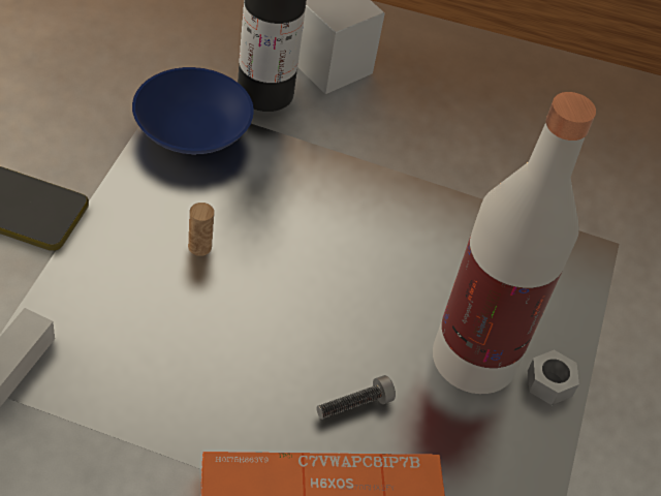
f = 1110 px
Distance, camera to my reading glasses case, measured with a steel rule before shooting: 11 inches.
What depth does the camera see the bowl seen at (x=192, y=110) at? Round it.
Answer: 44 inches
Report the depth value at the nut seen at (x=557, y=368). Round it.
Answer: 38 inches
